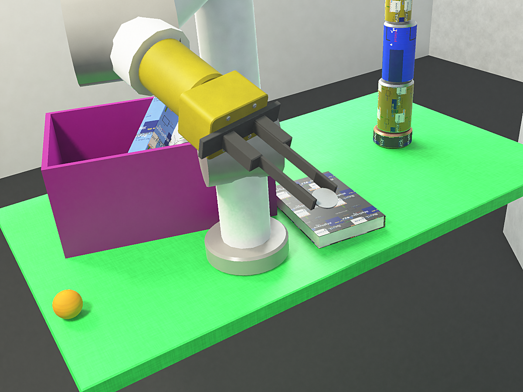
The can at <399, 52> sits 121 cm from the camera.
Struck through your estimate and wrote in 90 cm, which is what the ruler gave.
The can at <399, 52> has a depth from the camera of 90 cm.
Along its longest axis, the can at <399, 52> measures 9 cm.
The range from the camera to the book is 76.3 cm.
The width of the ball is 3.1 cm.
